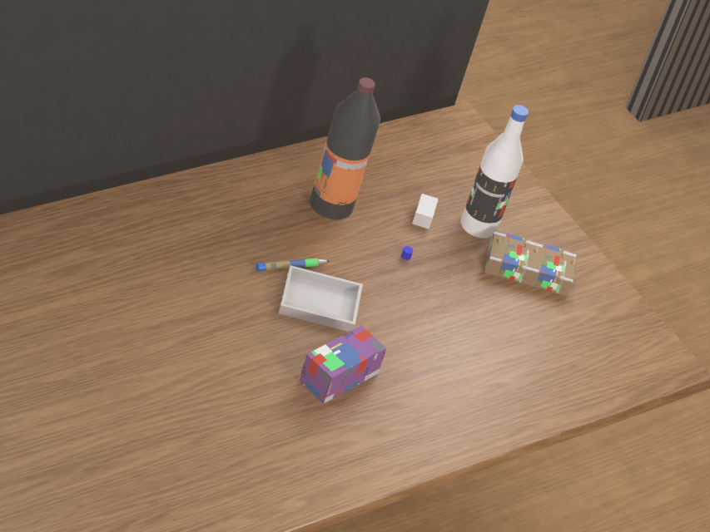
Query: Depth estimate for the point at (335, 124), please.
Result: It's about 392 cm away.
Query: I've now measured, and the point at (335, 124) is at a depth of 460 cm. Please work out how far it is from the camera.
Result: It's 460 cm.
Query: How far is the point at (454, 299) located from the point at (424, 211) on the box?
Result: Straight line: 25 cm.
